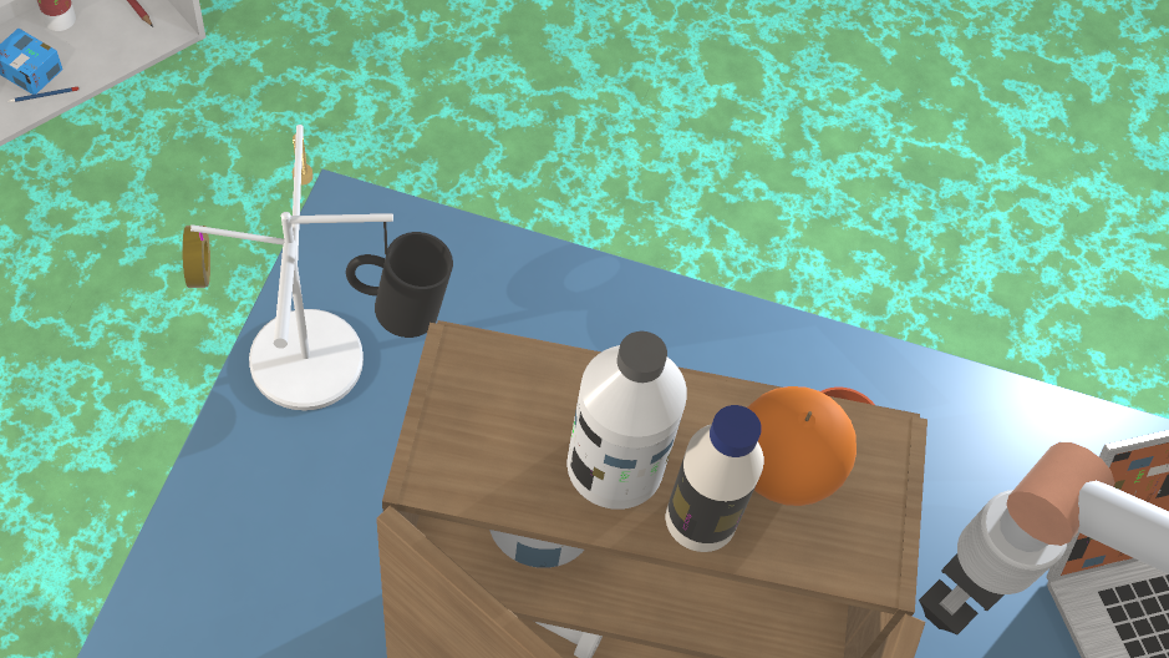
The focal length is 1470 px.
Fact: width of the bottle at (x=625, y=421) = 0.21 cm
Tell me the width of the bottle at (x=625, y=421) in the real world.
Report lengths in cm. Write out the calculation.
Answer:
0.21 cm can't be right, so I'll go by the picture.
Depth ≈ 94.4 cm
Opposite edges: (577, 409), (676, 429)
Span in pixels = √((676 − 577)² + (429 − 409)²) = 101 px
Actual span = depth × span in pixels / focal length = 94.4 × 101 / 1470 = 6.5 cm
